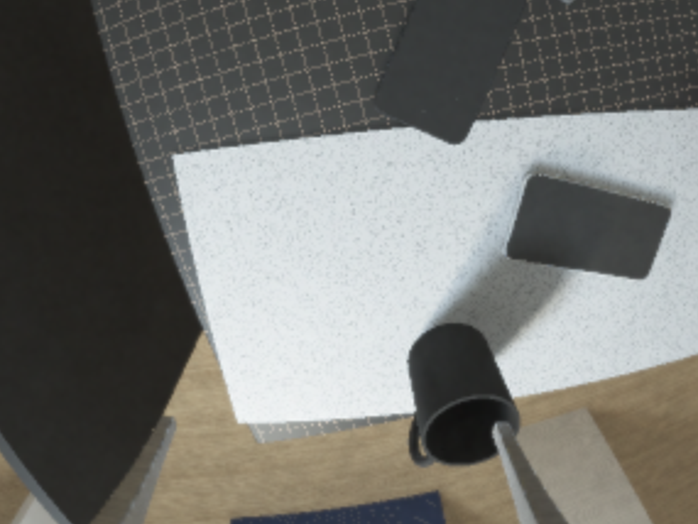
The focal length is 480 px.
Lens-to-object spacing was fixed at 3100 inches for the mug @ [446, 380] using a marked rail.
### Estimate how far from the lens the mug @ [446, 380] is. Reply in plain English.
3100 inches can't be right. It looks like about 14 inches.

